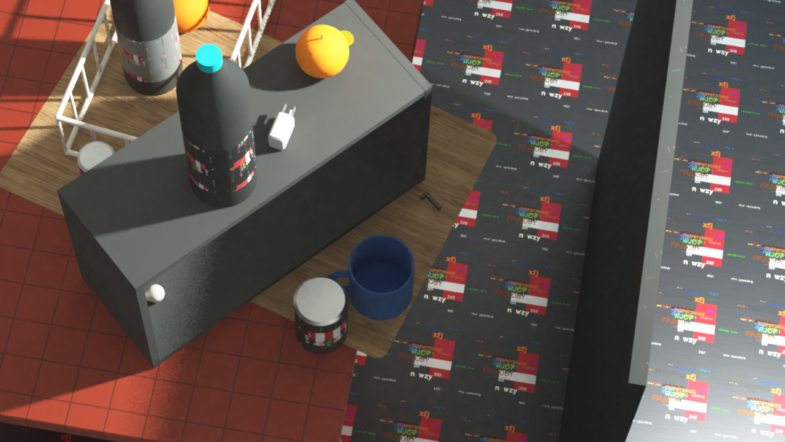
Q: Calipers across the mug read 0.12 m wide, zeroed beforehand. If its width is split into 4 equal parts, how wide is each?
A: That comes to 0.03 m.
